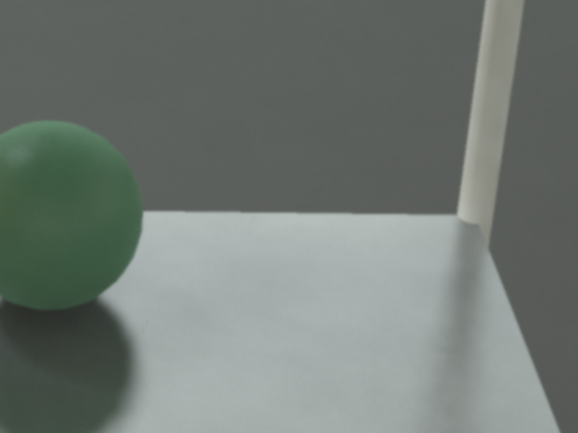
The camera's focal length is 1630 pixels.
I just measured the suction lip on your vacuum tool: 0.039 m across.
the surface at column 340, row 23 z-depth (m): 1.204
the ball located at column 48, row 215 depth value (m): 0.459
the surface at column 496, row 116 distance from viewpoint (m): 0.538
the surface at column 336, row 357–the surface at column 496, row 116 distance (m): 0.106
